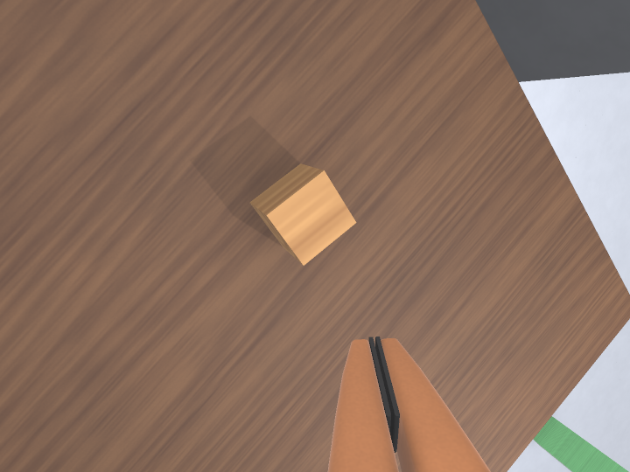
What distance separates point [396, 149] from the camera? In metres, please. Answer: 0.238 m
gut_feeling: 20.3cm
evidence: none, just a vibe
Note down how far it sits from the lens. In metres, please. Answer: 0.238 m
